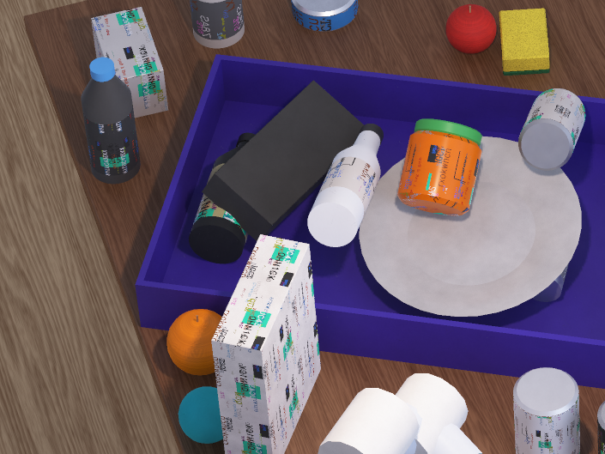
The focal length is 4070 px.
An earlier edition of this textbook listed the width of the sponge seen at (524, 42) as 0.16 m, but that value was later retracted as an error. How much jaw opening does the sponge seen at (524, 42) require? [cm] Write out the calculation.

Distance ≈ 512.7 cm
Endpoints: (501, 43), (547, 40)
Apparent span = √((547 - 501)² + (43 - 40)²) = 46 px
Physical span = distance · apparent span / focal length = 512.7 · 46 / 4070 = 5.8 cm
